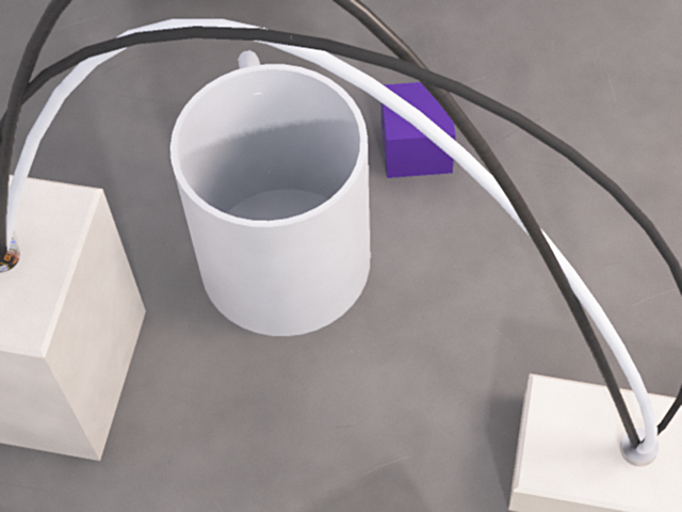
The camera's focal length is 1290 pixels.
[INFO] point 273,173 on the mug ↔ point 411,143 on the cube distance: 8cm
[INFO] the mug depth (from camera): 69cm
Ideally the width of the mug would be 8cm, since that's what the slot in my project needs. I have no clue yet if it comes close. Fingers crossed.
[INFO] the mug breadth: 9cm
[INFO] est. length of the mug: 14cm
